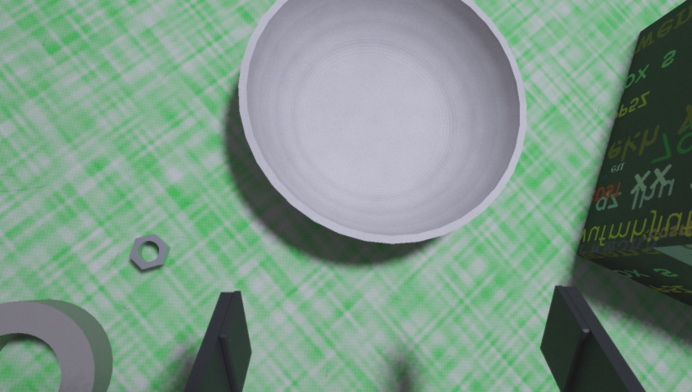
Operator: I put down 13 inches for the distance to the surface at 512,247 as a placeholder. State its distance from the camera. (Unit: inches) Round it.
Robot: Somewhere near 8 inches.
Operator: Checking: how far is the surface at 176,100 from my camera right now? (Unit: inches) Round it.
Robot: I'd say 8 inches.
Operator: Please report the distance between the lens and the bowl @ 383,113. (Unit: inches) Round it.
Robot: Looks like 8 inches.
